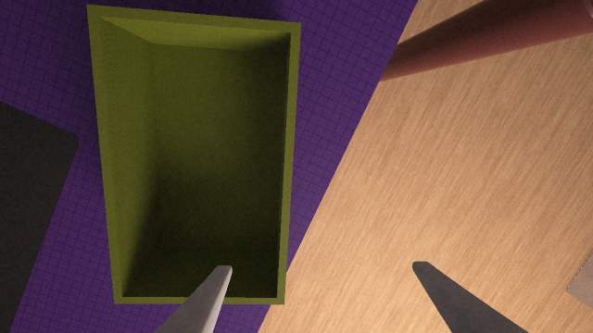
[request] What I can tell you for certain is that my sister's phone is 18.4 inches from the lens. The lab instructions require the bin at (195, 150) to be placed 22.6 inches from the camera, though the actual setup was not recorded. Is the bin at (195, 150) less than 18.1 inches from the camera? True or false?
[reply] true
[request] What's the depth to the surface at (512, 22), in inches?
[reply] about 14.3 inches
